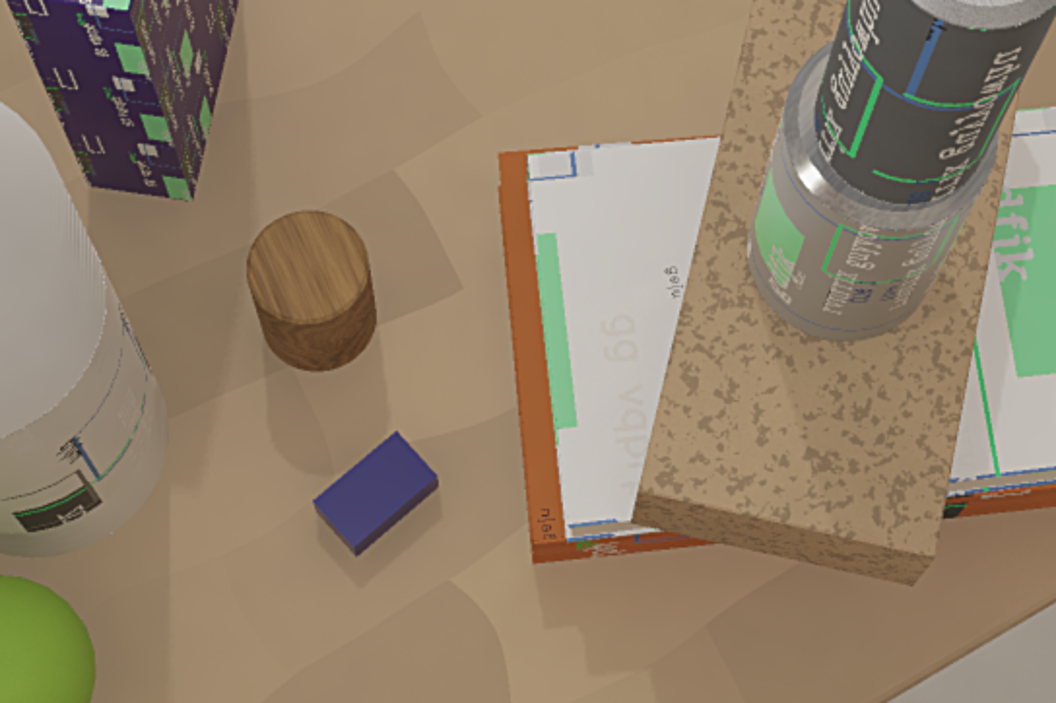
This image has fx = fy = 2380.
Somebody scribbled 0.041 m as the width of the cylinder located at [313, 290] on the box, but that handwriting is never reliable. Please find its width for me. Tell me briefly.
About 0.04 m.

